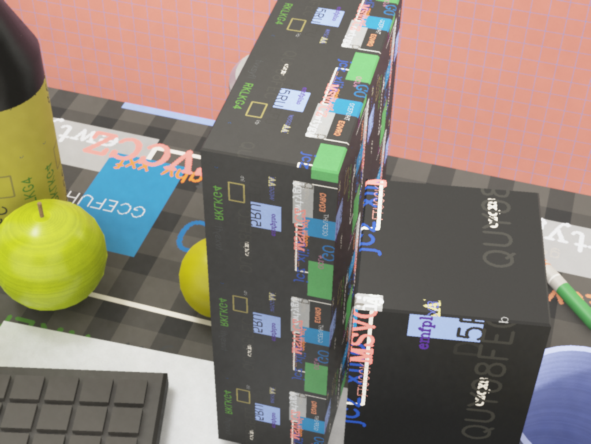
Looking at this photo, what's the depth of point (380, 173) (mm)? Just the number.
576
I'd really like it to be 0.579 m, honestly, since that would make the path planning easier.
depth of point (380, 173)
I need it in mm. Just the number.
576
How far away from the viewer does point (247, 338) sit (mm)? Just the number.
499
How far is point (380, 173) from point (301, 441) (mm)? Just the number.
152
